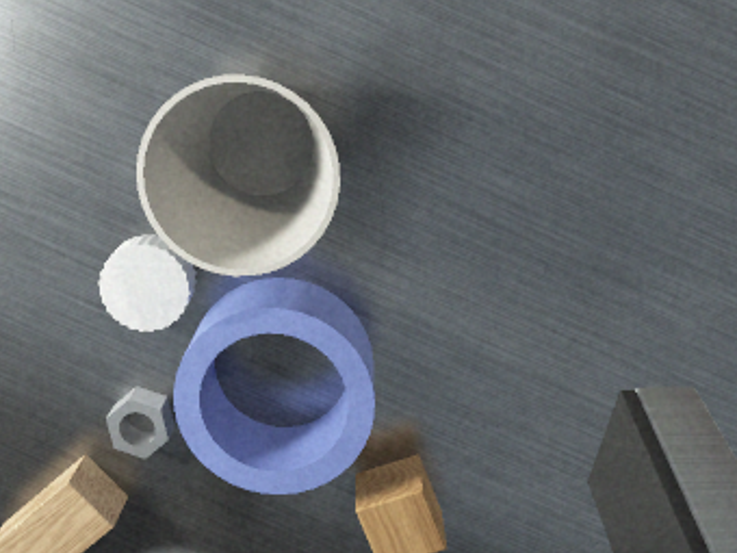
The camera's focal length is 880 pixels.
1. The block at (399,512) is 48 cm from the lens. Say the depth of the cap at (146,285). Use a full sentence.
The camera sees the cap at (146,285) at a depth of 46 cm.
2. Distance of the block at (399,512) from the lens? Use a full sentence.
The block at (399,512) sits 48 cm from the camera.
